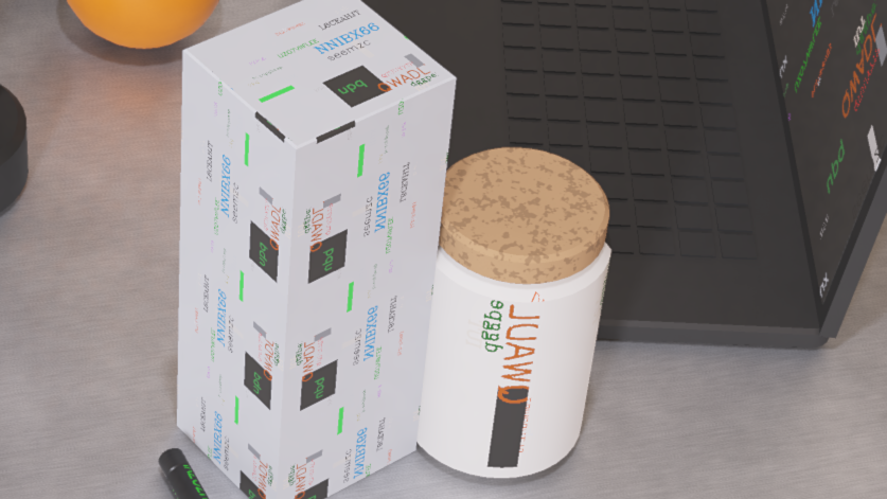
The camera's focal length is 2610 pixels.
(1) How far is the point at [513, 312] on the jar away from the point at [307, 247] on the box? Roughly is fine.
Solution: Roughly 4 in in a straight line.
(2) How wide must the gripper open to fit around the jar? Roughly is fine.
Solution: 3 in, roughly.
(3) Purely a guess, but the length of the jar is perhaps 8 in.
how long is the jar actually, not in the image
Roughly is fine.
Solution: I make the jar about 5 in.
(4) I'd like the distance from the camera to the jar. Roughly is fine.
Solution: Close to 41 in.
